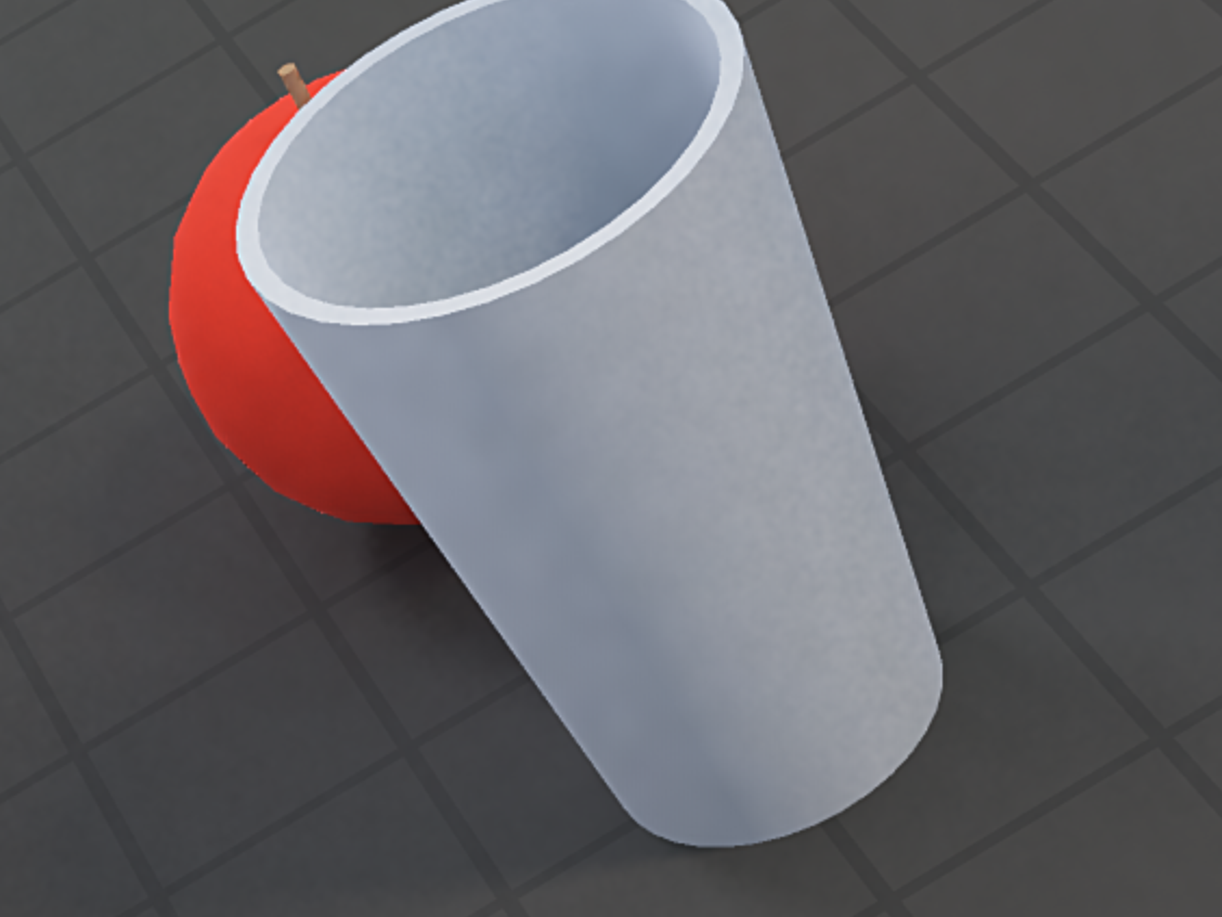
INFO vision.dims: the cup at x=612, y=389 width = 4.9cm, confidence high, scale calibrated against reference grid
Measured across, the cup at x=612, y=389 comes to 4.9cm.
